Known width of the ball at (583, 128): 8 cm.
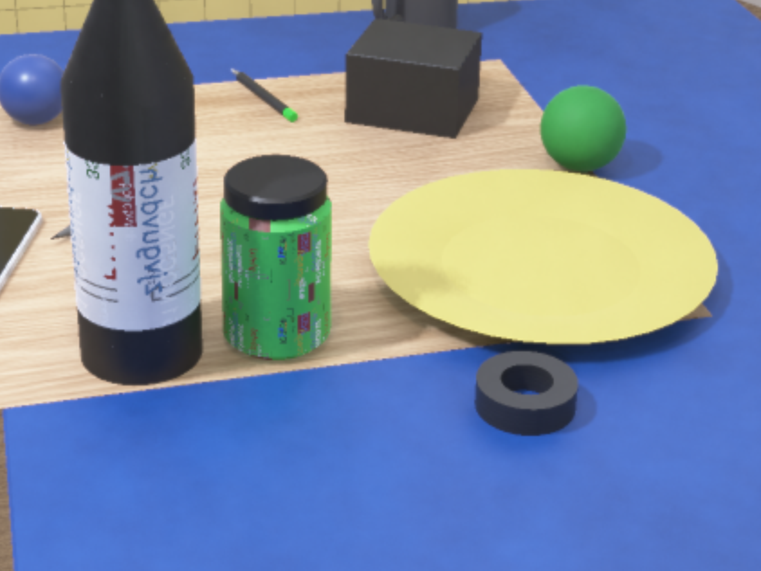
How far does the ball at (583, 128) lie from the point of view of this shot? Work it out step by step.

Physical size ≈ 8.0 cm (given)
Endpoints: (540, 128), (624, 128)
Size in the image = 624 − 540 = 84 px
Focal length ≈ 1590 px
Distance = focal length × physical size ÷ size in the image = 1590 × 8.0 ÷ 84 = 151.4 cm
